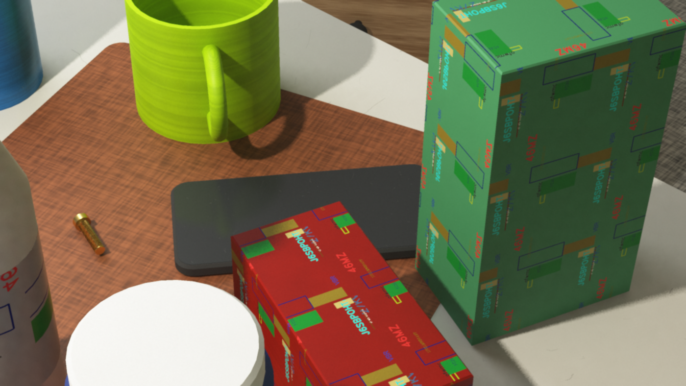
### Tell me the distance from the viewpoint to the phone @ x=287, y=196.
74.6 centimetres

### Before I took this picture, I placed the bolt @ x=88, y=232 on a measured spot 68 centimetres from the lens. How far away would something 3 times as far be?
204 centimetres

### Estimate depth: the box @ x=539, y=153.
56.6 centimetres

